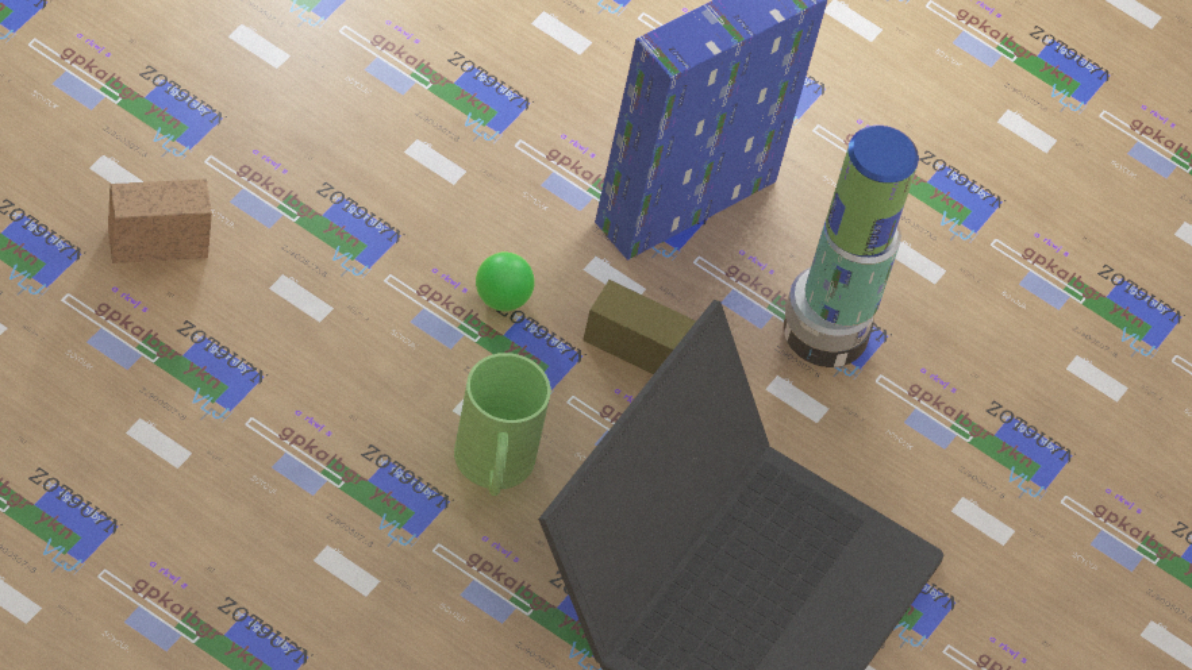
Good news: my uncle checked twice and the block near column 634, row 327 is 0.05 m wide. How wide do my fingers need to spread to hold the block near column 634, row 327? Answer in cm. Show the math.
True size ≈ 5.0 cm (as stated)
No estimate is needed, so the answer is 5.0 cm.
